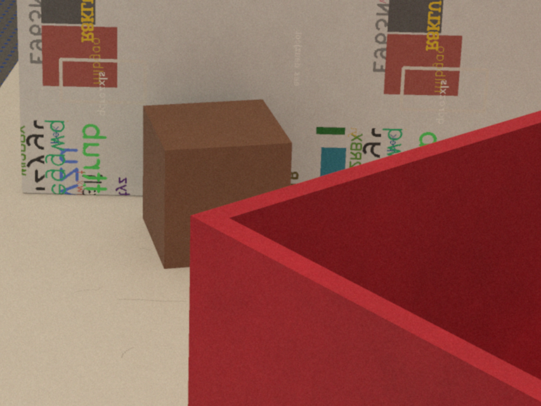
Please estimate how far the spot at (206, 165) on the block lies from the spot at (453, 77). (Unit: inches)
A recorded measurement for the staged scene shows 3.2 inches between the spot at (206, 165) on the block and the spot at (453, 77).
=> 3.2 inches
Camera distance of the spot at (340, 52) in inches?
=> 19.1 inches
